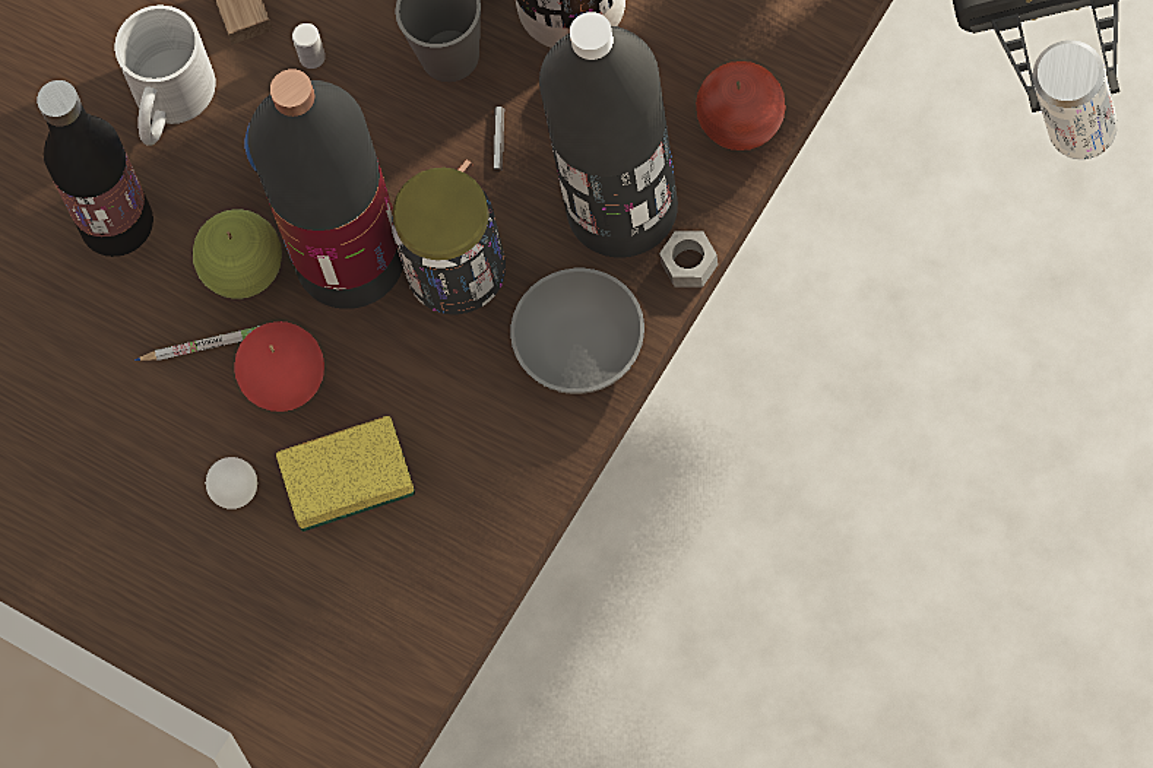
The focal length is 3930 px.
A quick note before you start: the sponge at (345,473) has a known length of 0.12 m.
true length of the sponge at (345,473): 0.12 m.
